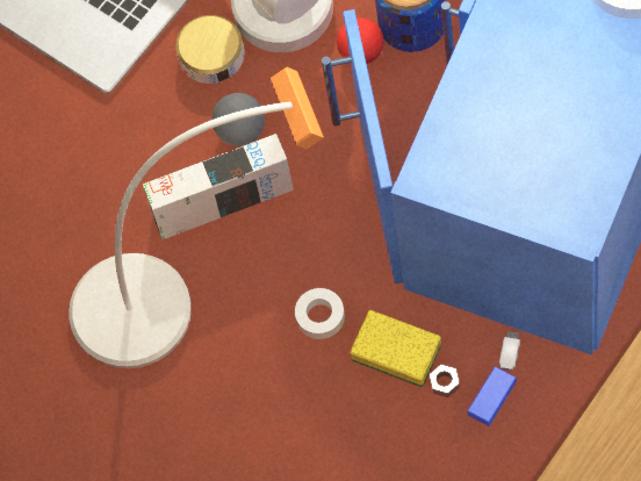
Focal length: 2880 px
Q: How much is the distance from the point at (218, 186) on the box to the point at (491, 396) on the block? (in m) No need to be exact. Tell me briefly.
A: Close to 0.4 m.
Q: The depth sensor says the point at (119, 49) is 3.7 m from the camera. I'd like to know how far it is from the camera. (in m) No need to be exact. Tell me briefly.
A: According to the information above, 3.7 m.
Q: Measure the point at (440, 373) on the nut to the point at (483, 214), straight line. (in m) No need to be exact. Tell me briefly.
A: 0.3 m
